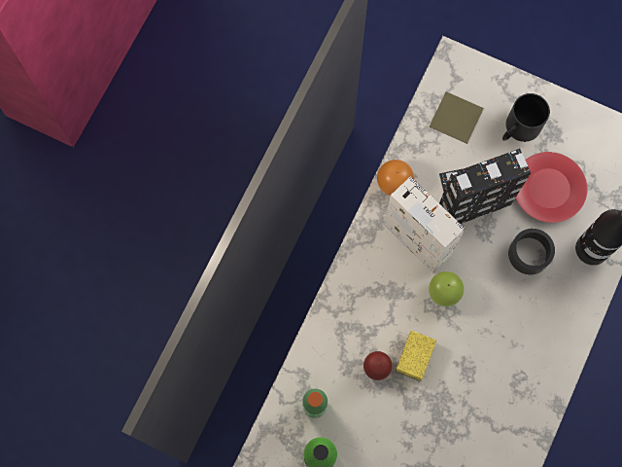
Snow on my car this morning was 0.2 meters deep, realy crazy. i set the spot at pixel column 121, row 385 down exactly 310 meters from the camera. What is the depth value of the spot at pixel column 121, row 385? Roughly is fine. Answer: I think there's been a mix-up: it looks like 3.2 meters, not 310 meters.
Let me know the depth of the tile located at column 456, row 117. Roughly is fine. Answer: 2.5 meters
